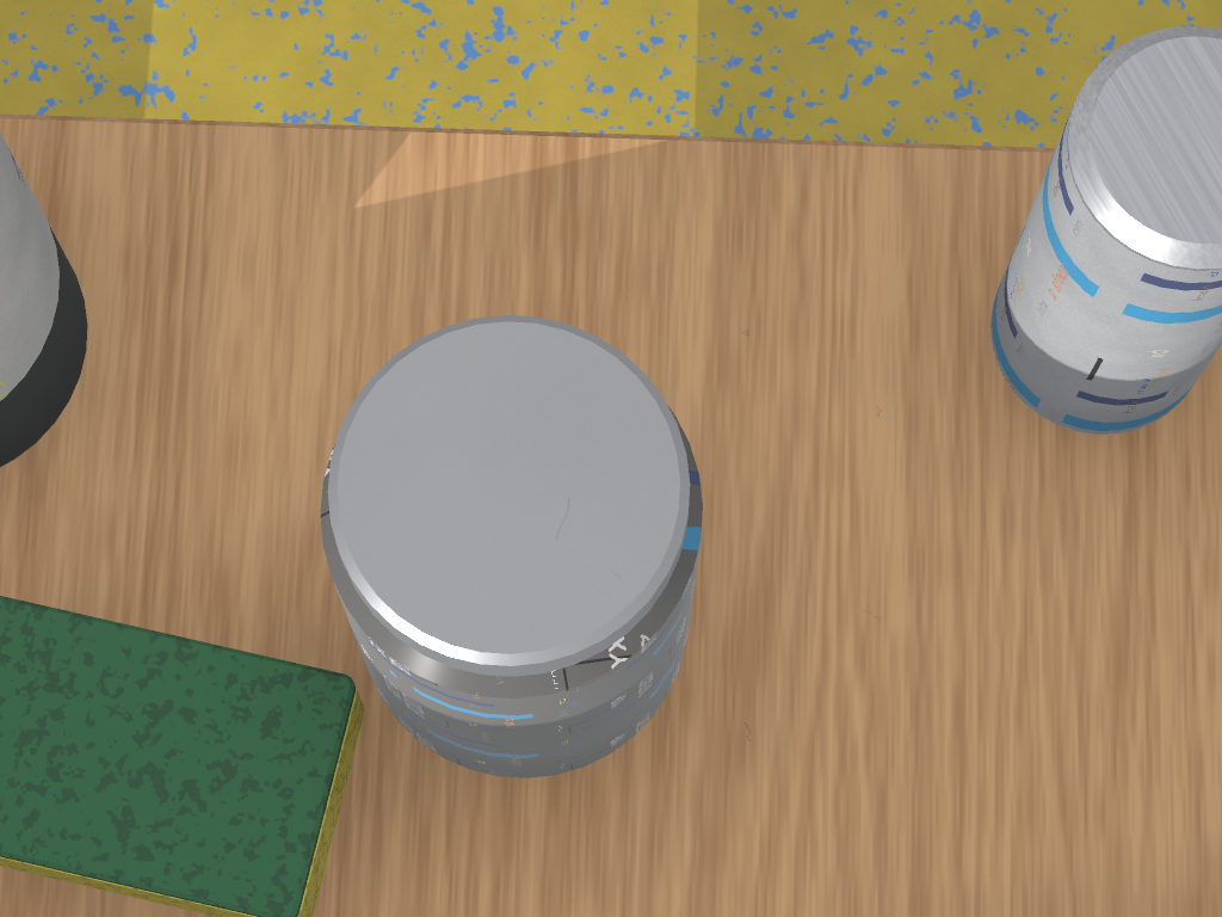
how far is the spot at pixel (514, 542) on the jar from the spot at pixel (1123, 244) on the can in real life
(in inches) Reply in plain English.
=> It comes to 5.4 in.
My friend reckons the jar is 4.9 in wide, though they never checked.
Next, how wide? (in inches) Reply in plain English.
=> Maybe 3 in.
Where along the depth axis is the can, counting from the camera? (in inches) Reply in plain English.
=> The camera is 23.9 in from the can.
